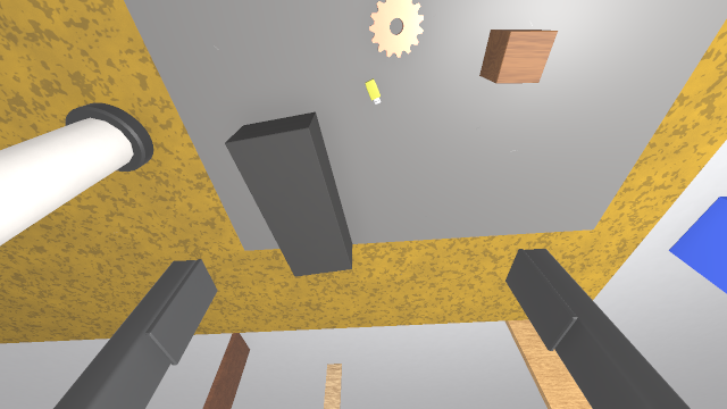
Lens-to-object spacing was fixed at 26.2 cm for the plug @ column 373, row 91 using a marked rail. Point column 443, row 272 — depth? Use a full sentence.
The range from the camera to point column 443, row 272 is 44.3 cm.
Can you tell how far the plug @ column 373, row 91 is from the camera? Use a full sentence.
Measured from the camera, the plug @ column 373, row 91 is 26.2 cm away.
